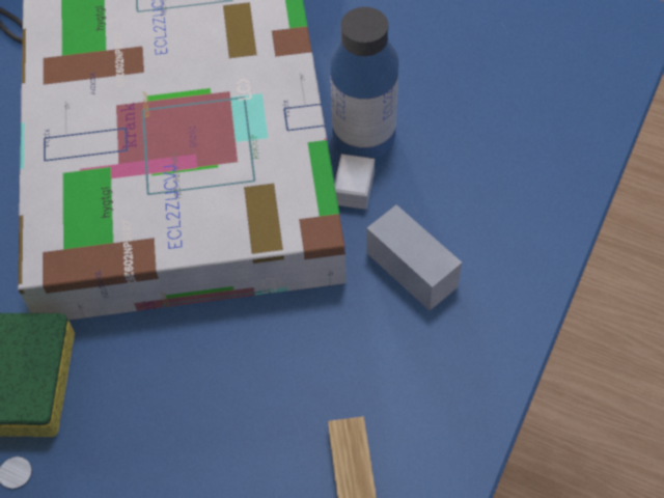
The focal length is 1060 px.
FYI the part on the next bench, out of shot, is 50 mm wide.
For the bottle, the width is 44 mm.
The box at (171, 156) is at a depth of 701 mm.
